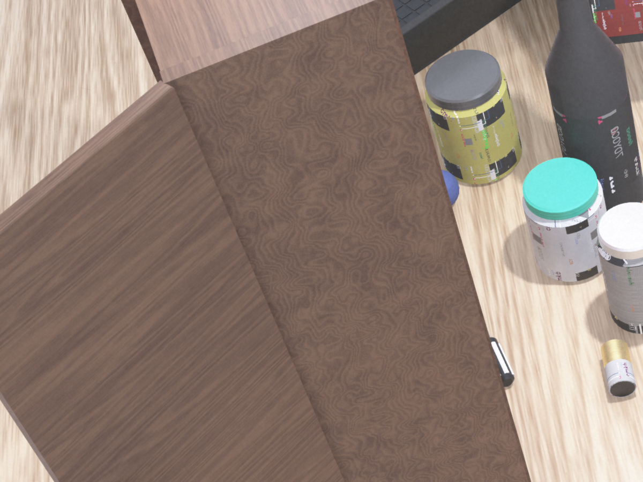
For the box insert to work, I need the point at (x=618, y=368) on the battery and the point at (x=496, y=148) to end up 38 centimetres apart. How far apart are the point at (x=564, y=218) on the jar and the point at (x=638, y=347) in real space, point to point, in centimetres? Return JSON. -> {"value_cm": 14.3}
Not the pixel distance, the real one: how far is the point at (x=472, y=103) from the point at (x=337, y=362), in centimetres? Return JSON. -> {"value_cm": 48.1}
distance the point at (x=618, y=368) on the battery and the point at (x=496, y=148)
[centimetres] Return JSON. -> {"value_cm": 30.6}
